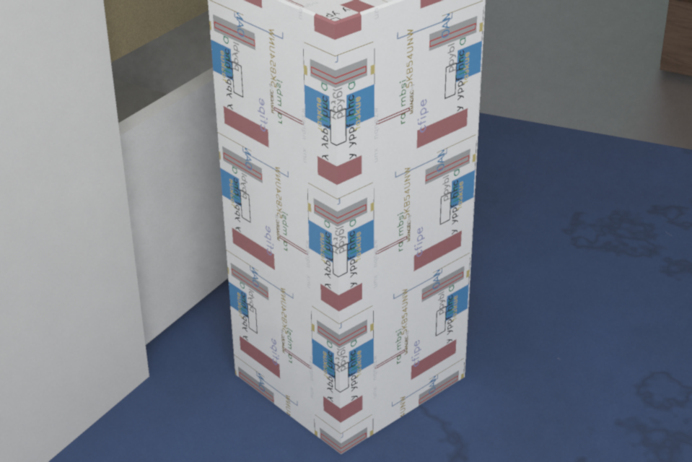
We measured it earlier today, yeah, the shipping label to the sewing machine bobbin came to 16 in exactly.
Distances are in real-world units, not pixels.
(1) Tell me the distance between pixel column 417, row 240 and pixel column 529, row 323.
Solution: 4.7 in
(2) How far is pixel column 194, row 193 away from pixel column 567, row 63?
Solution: 82.2 in
